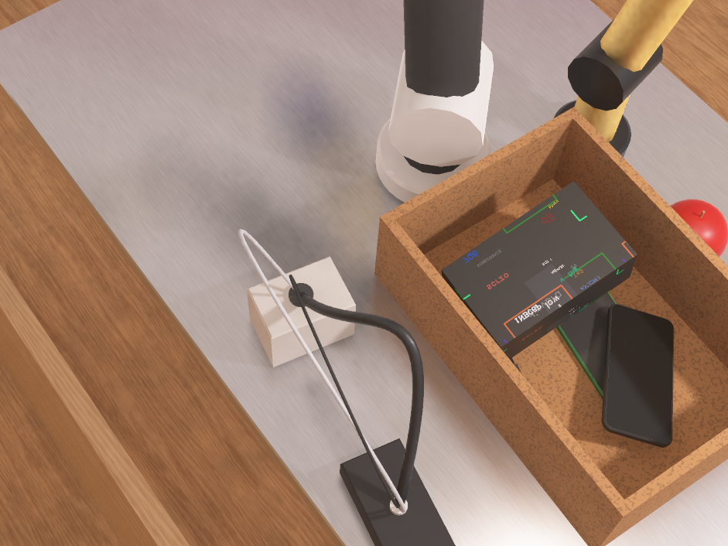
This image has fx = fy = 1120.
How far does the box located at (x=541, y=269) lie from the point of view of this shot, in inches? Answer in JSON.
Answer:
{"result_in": 45.5}
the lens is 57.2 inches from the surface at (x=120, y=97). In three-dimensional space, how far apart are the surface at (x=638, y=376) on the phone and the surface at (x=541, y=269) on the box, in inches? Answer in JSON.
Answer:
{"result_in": 6.5}
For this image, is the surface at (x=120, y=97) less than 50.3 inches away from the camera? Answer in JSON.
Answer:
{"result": false}
